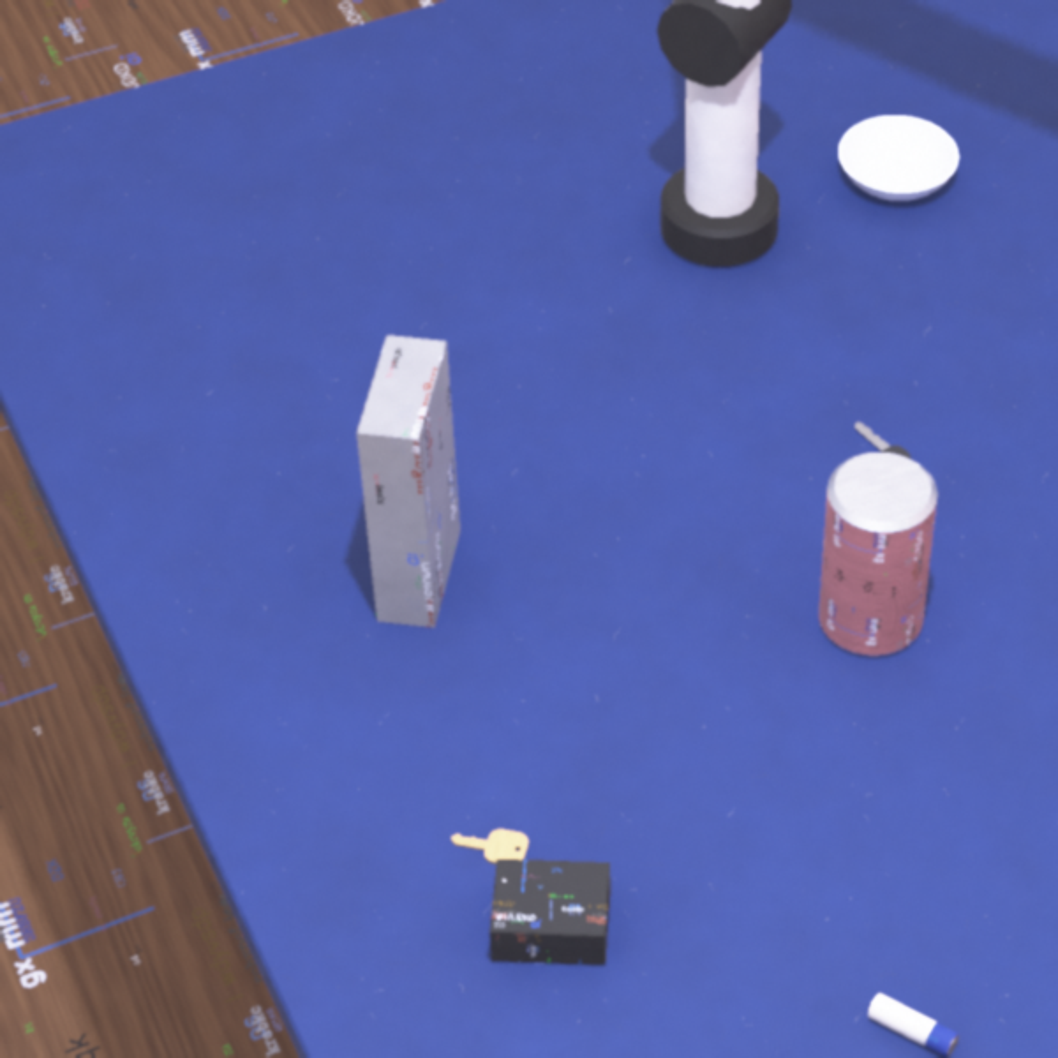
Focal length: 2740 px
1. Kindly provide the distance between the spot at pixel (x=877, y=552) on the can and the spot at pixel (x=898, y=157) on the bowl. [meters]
roughly 0.5 m
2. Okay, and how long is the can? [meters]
roughly 0.13 m
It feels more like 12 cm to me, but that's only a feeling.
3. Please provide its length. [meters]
roughly 0.13 m
